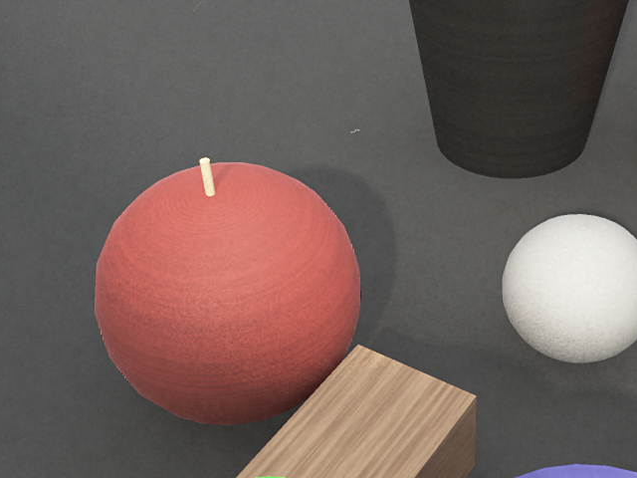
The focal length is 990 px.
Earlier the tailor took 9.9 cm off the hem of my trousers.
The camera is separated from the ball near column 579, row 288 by 26.7 cm.
